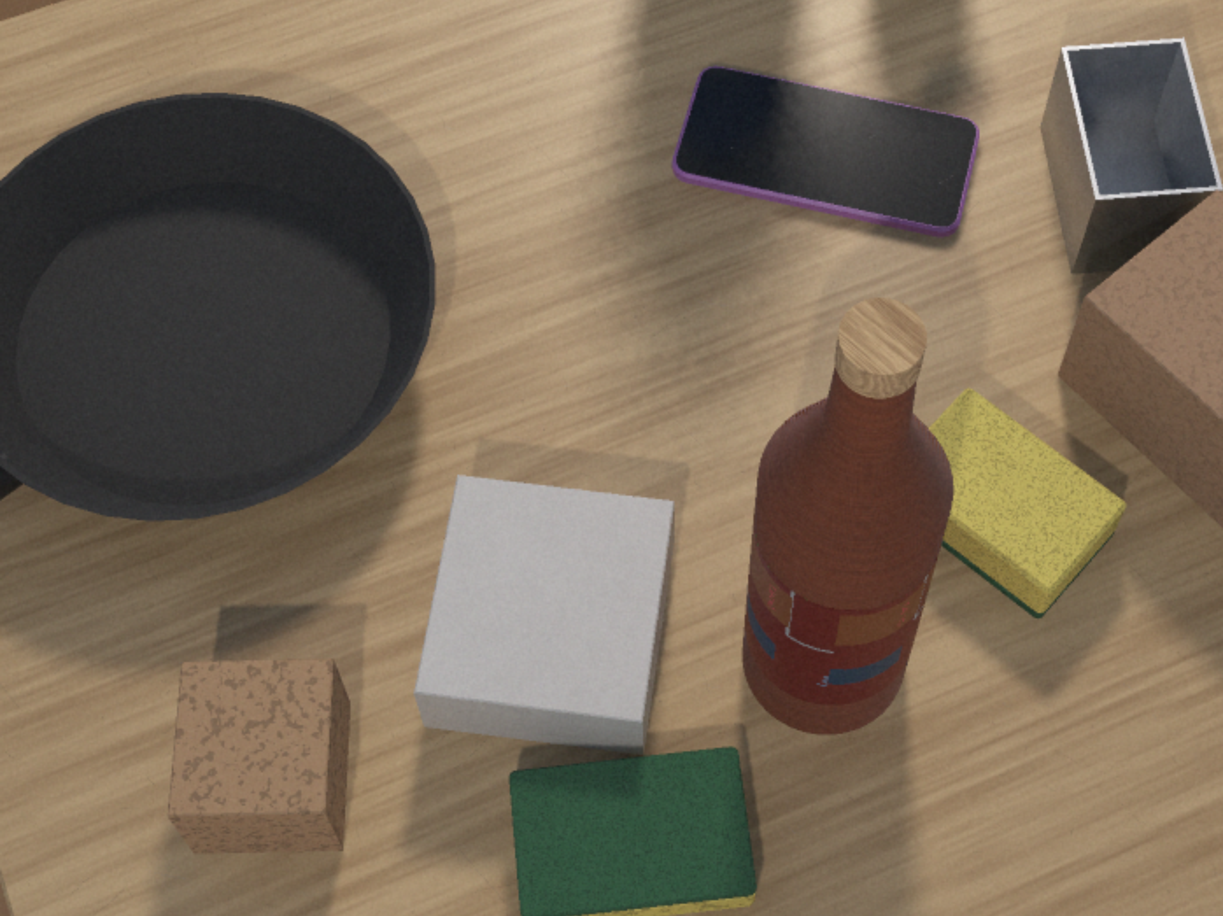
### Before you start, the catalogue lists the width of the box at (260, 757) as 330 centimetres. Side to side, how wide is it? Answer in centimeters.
I think there's been a mix-up: it looks like 7.6 centimetres, not 330 centimetres.

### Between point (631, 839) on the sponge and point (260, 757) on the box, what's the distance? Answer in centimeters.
I'd say 16.3 centimetres.

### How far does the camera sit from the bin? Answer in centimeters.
That's 110.9 centimetres.

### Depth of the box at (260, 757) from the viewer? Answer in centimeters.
About 89.6 centimetres from the camera.

